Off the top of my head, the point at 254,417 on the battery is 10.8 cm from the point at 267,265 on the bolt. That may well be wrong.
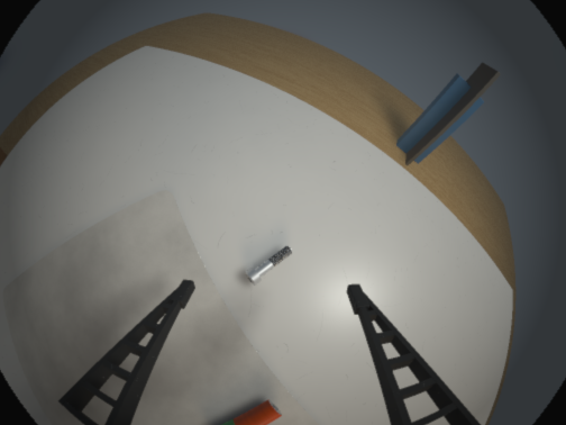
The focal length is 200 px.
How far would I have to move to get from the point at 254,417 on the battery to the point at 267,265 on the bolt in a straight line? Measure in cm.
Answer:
~14.4 cm
